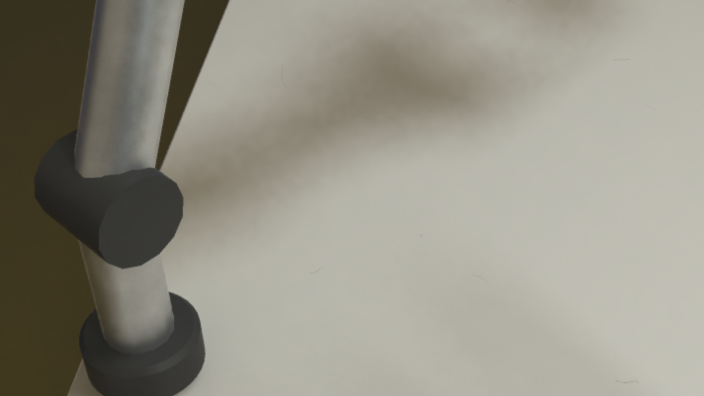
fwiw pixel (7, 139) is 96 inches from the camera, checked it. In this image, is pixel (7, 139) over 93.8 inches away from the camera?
Yes.

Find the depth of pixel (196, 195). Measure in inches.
40.8

